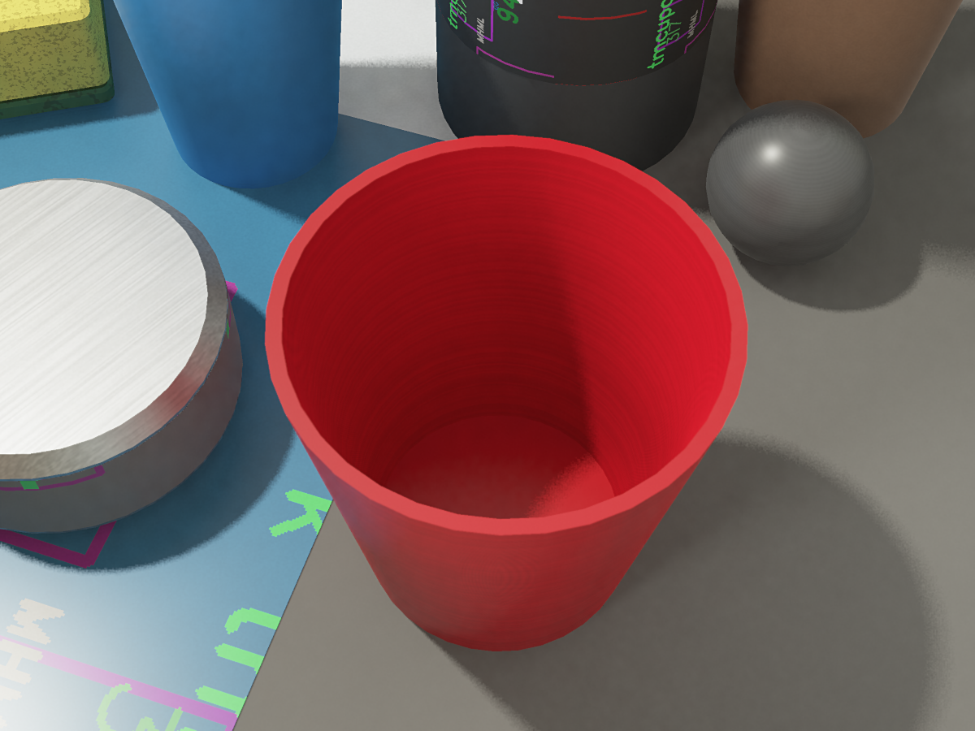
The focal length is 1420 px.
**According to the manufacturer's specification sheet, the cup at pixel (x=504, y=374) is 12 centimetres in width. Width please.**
12 centimetres wide.

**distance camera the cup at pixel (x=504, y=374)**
Depth: 47 centimetres.

